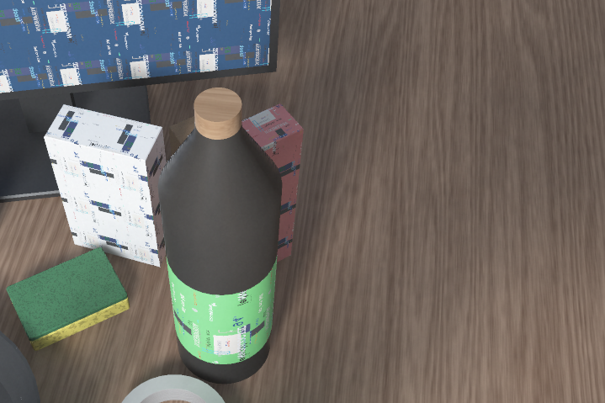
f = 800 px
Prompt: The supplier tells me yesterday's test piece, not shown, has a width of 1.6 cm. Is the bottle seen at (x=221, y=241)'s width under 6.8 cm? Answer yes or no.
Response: no

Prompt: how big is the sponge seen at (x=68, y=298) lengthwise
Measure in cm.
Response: 9.9

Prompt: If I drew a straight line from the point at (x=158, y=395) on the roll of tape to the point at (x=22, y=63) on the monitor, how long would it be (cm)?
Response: 36.3

